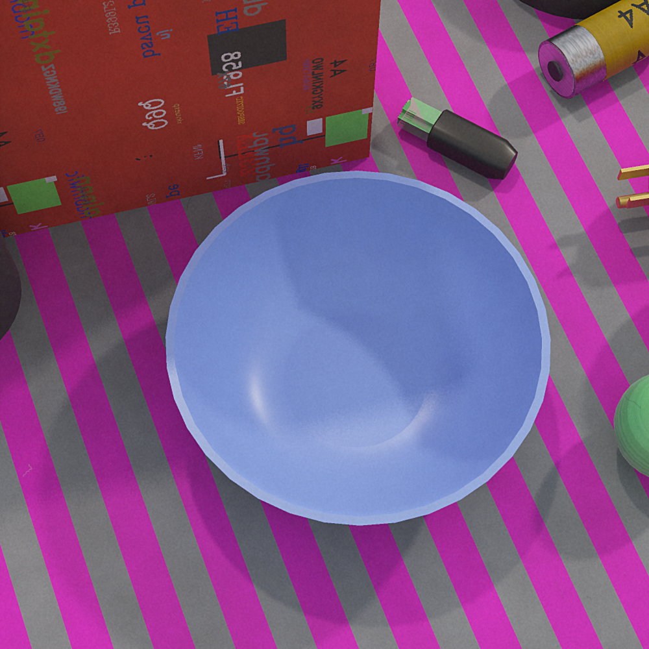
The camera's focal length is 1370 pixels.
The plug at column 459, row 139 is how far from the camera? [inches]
21.5
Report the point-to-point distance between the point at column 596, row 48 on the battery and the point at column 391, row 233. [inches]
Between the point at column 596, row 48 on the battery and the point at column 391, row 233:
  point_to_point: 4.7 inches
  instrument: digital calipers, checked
4.7
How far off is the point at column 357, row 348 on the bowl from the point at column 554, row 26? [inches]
6.9
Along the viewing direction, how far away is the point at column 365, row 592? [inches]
19.3
